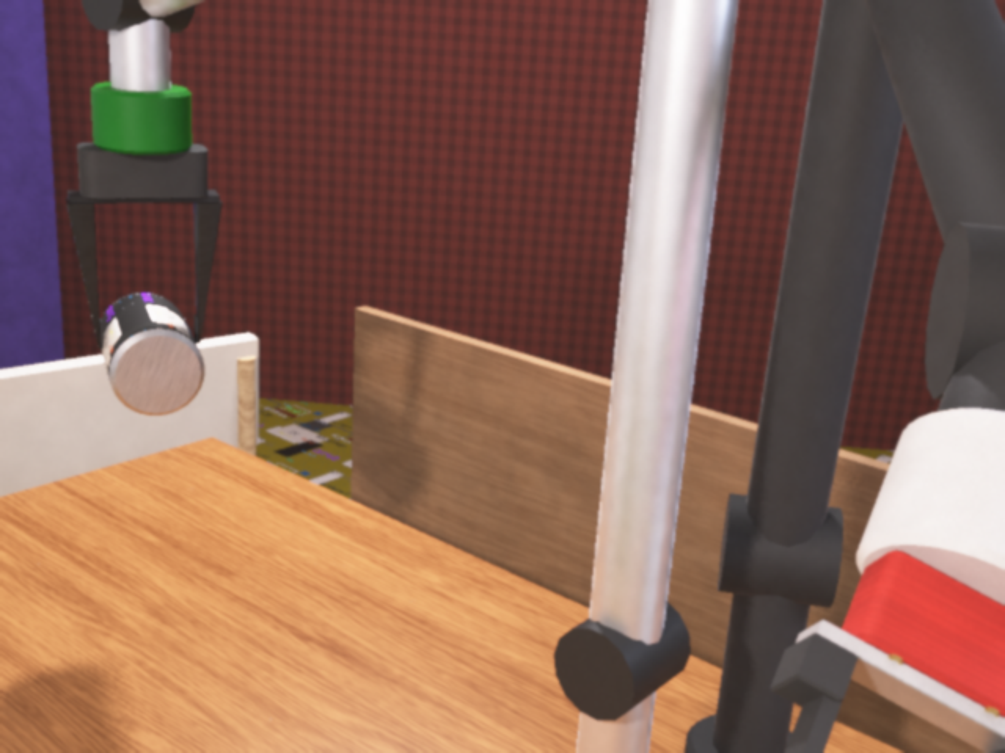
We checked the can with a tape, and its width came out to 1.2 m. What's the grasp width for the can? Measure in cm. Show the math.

1.2 m can't be right, so I'll go by the picture.
Depth ≈ 89.3 cm
Edge pixels: (109, 374), (190, 334)
Span in the image = √((190 - 109)² + (374 - 334)²) = 90 px
Focal length ≈ 1130 px
Real span = depth · span in the image / focal length = 89.3 · 90 / 1130 = 7.1 cm
